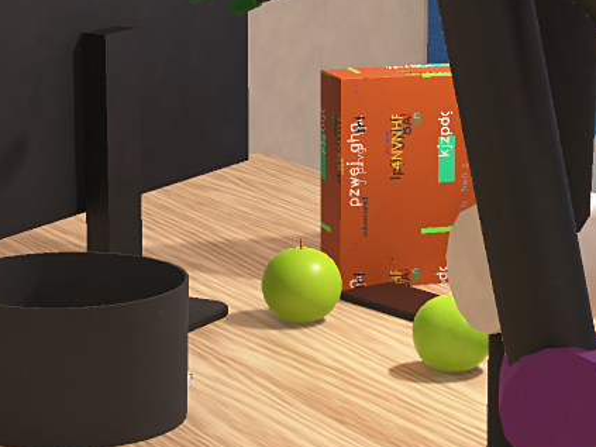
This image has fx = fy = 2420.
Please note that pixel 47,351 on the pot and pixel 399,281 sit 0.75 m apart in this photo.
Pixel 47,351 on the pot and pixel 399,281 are 0.75 m apart.
